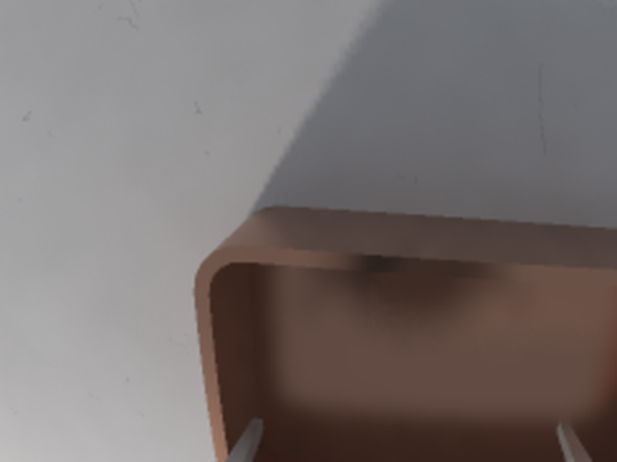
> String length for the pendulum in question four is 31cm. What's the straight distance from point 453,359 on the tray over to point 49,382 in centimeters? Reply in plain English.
Roughly 19cm.
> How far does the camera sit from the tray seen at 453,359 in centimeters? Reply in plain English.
Around 19cm.
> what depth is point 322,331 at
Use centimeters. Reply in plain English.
It's 20cm away.
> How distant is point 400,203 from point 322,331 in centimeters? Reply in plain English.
They're about 6cm apart.
